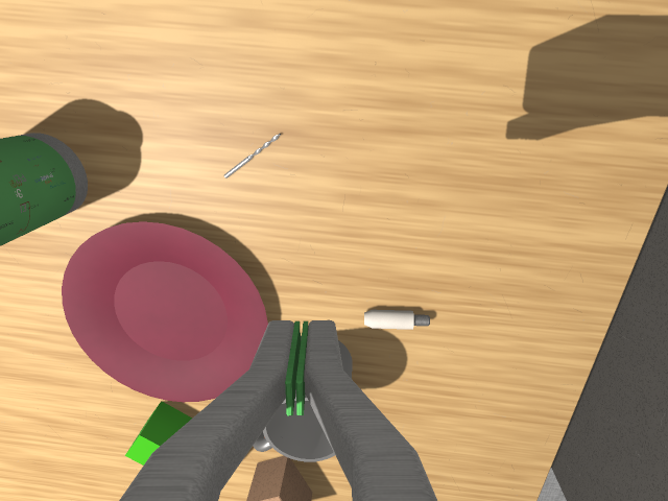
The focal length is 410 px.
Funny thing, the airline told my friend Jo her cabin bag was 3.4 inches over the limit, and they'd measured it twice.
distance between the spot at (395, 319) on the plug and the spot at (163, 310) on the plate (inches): 8
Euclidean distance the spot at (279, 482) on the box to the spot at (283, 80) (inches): 14
